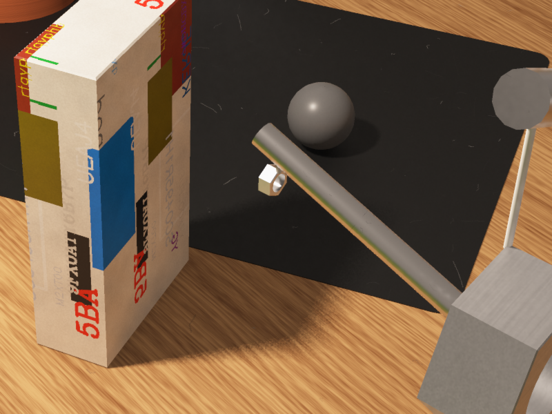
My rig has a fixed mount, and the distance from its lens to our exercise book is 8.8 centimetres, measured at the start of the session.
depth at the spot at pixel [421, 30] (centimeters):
91.2
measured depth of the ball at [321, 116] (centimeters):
76.6
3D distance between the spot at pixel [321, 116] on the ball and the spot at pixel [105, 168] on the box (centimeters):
21.9
